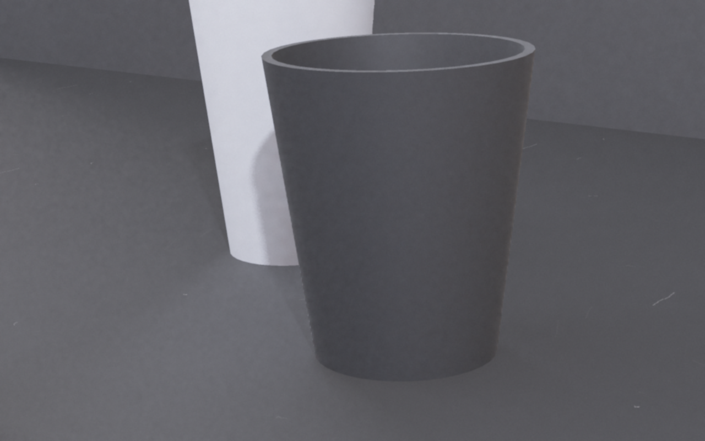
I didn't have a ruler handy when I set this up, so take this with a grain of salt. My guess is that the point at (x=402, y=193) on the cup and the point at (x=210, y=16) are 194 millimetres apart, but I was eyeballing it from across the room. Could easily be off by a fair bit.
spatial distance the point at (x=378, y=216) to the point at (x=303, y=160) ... 27 millimetres
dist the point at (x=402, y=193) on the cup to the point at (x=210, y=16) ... 156 millimetres
